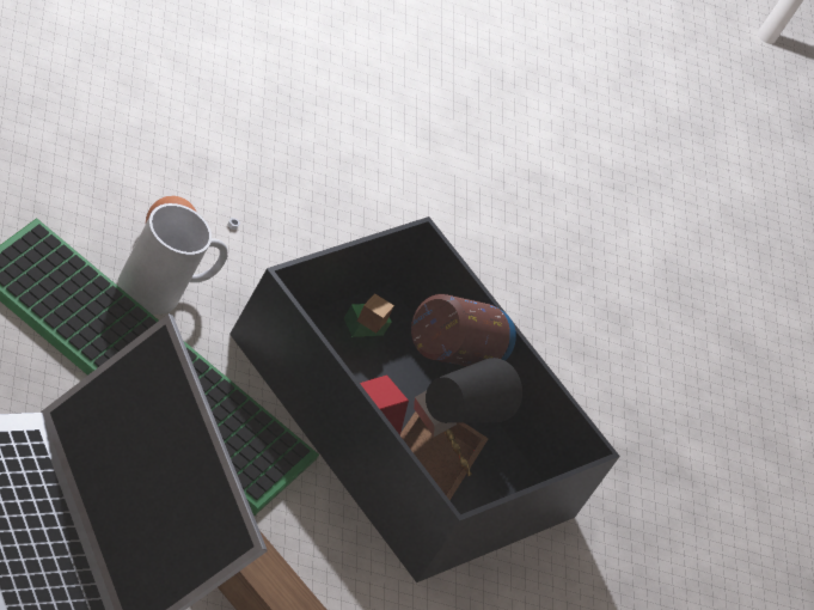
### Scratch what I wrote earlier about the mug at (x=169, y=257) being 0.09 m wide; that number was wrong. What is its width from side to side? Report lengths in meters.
0.12 m.

